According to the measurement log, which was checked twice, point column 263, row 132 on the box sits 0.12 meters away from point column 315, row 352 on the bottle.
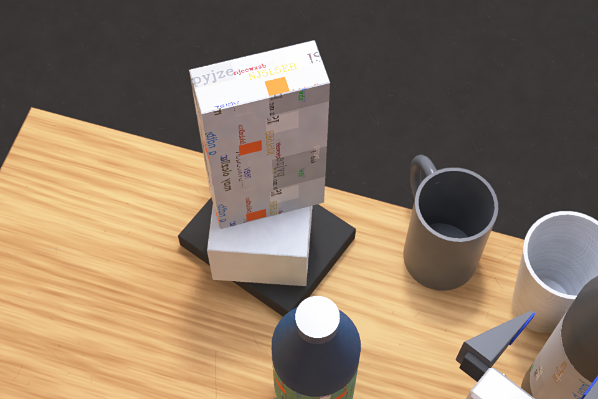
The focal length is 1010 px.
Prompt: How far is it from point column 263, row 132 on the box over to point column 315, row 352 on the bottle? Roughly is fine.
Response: 0.12 meters

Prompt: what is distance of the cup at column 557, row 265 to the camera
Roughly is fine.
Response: approximately 0.66 meters

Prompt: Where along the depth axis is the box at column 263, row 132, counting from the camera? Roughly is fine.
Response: approximately 0.54 meters

